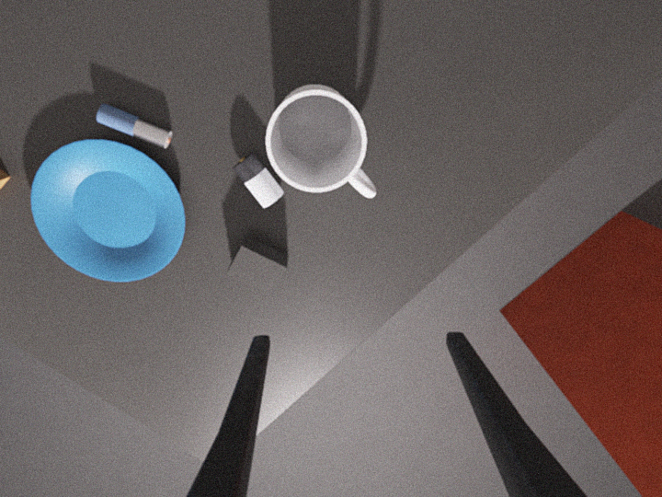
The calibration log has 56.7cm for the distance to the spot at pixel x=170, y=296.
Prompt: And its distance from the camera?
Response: 56.7cm

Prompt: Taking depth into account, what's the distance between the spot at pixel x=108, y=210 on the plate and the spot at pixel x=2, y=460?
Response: 204.6cm

